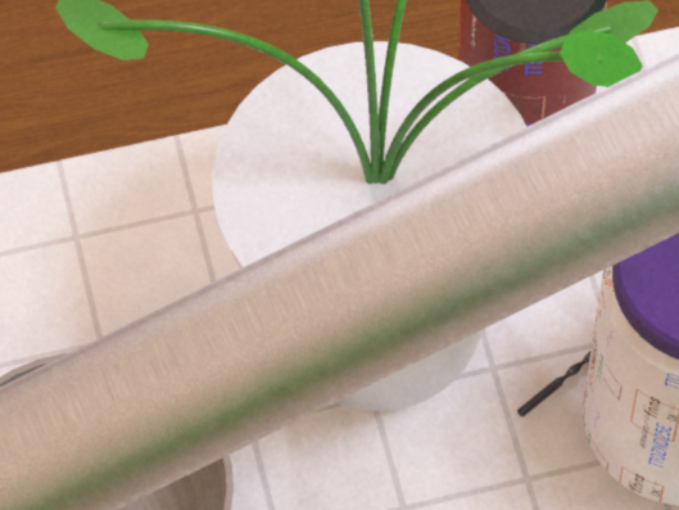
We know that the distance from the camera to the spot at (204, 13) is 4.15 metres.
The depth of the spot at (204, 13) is 4.15 metres.
